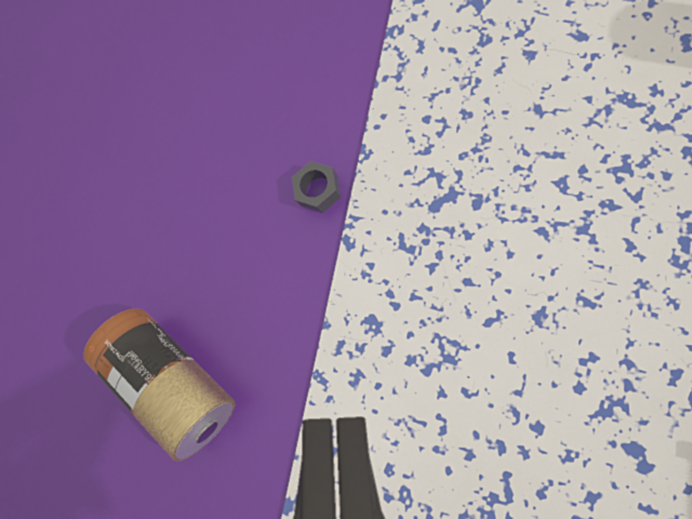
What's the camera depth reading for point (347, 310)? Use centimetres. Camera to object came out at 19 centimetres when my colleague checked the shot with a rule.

19 centimetres

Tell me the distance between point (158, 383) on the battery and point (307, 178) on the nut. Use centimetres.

around 8.6 centimetres

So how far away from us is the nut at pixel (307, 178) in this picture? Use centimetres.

around 20.2 centimetres

